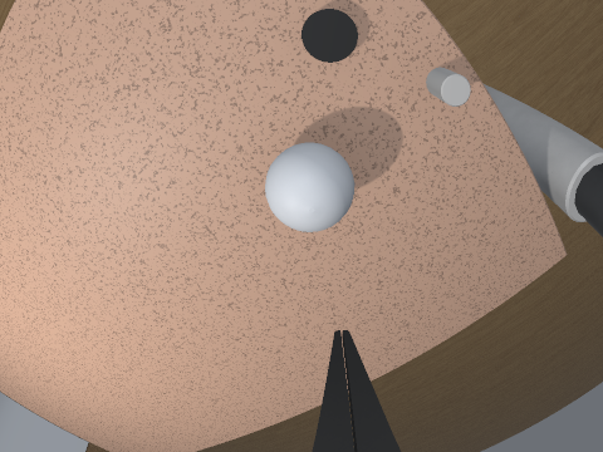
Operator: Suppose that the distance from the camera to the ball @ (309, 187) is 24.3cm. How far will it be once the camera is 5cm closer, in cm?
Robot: That comes to 19.3cm.
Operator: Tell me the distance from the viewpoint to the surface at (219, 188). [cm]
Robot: It's 31.7cm away.
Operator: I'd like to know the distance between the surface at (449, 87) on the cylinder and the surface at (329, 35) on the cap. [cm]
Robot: It comes to 9.6cm.
